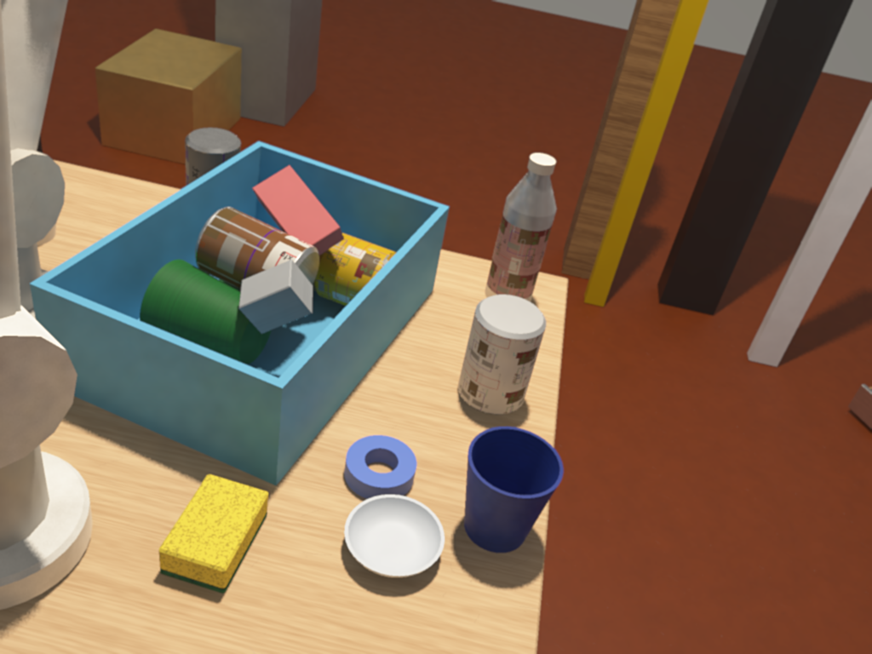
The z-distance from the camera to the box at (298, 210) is 36.4 in.
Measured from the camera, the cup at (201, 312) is 32.6 in away.
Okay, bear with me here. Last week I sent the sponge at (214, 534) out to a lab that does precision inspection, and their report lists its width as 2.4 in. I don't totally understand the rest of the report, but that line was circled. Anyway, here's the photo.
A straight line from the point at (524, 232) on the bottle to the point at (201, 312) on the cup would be 15.2 in long.
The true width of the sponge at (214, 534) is 2.4 in.
